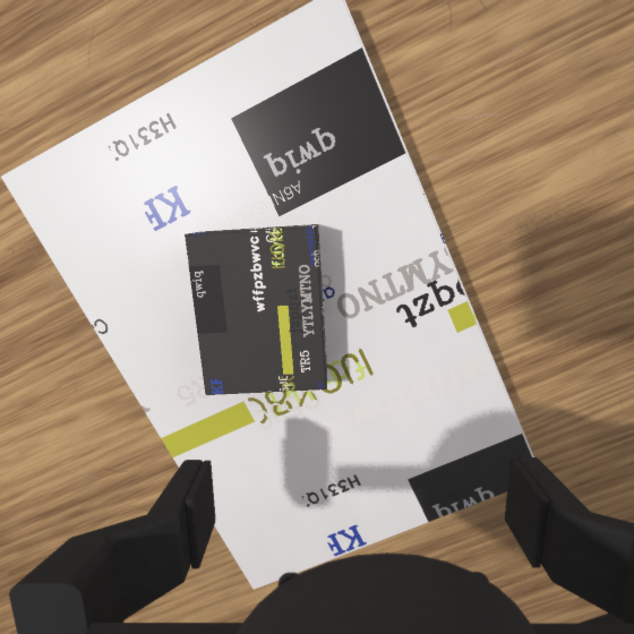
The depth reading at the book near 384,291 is 187 mm.
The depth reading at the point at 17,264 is 211 mm.
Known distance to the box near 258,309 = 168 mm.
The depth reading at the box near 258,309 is 168 mm.
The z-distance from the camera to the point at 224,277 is 166 mm.
